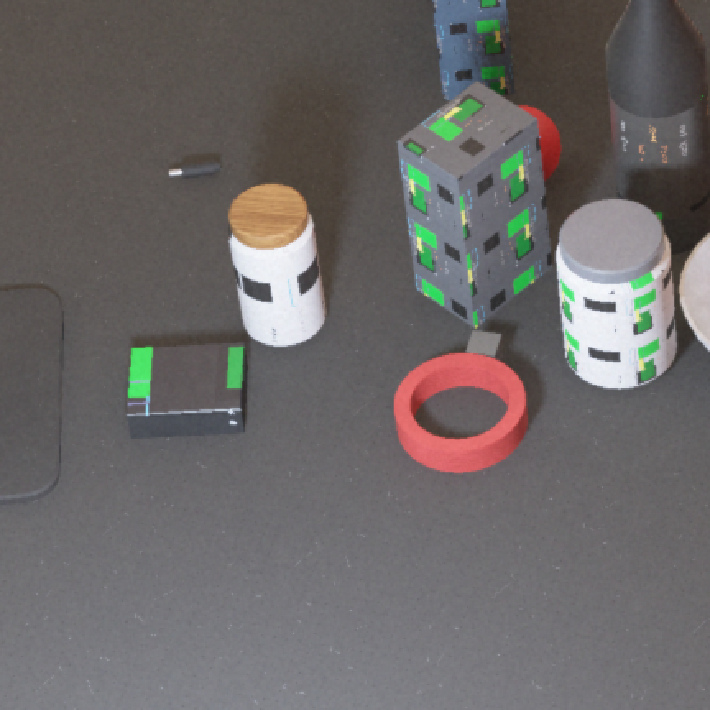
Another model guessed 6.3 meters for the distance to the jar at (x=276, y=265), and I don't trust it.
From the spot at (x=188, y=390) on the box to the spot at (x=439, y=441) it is 0.2 meters.
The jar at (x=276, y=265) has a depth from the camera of 3.2 meters.
